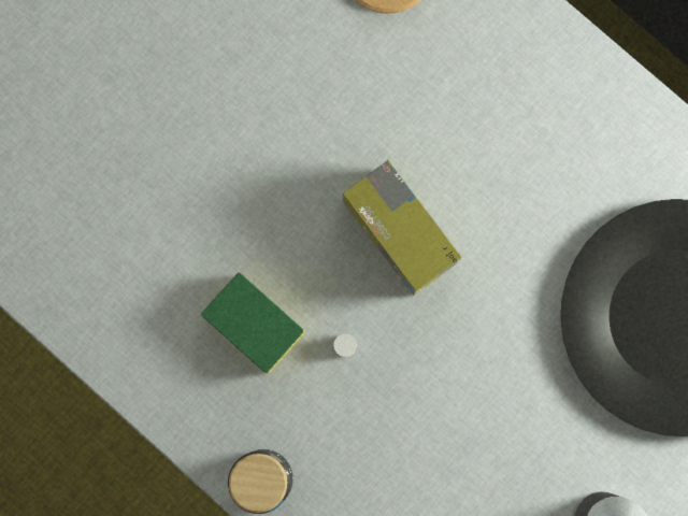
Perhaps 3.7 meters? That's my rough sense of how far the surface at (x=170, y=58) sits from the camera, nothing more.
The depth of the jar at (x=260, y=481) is 1.6 meters.
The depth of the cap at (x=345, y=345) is 1.7 meters.
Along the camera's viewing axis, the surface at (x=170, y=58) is 1.75 meters out.
